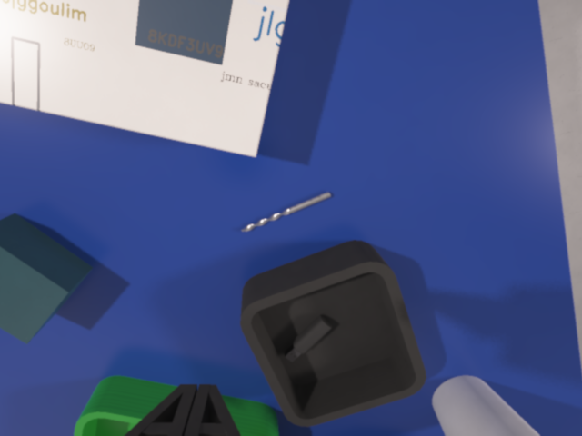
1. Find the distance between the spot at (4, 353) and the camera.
10.2 in
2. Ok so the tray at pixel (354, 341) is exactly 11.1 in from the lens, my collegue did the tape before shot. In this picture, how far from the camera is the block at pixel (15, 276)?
7.9 in
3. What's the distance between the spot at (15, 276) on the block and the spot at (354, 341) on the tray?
9.8 in
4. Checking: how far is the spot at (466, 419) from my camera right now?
10.7 in
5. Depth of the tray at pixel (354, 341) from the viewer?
11.1 in
